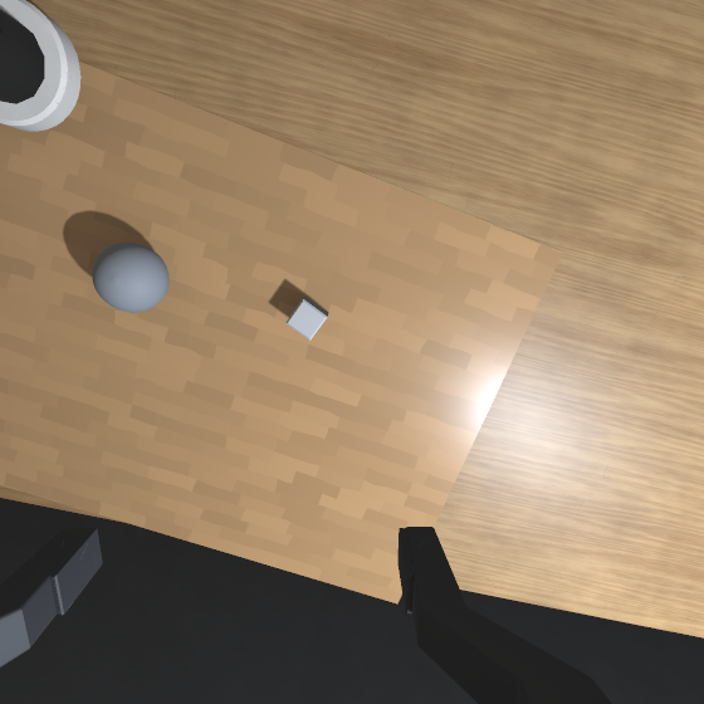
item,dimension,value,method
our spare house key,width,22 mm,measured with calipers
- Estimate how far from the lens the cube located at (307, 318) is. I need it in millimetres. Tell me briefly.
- That's 373 mm.
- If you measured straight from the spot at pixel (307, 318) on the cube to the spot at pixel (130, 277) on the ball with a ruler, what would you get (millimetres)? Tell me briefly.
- I get 140 mm.
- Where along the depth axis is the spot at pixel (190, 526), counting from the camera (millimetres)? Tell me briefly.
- Roughly 451 mm.
